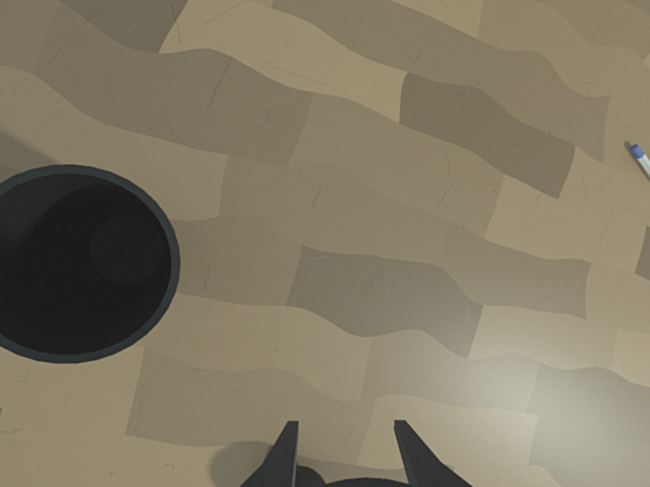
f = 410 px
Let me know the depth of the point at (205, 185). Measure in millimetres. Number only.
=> 253
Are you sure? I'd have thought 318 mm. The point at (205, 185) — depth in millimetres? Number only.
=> 253
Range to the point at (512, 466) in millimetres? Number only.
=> 333
